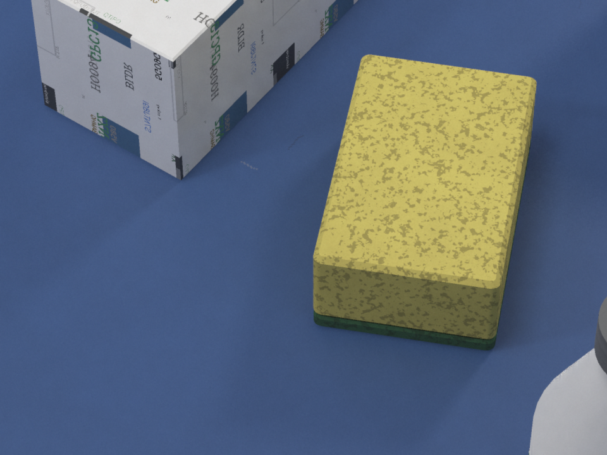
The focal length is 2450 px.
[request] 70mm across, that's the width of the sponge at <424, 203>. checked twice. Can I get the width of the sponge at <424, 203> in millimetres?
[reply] 70mm, going by the figure you gave.
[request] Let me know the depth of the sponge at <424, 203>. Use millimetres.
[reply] Depth: 902mm.
